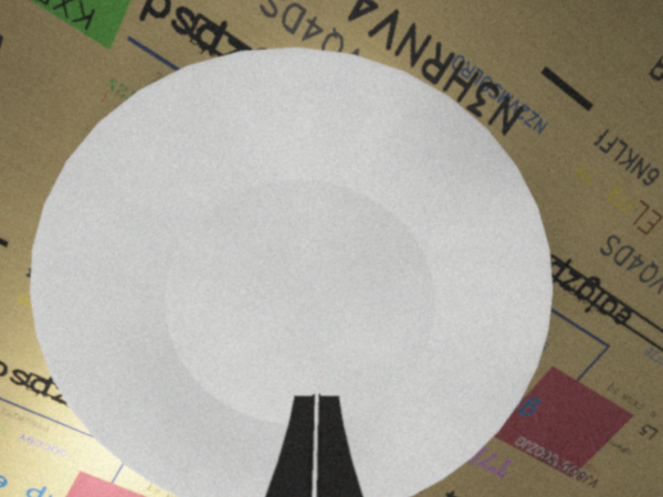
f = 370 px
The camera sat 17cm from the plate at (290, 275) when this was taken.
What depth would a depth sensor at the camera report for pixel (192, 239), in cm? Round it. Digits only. 16
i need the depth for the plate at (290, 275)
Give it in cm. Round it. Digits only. 17
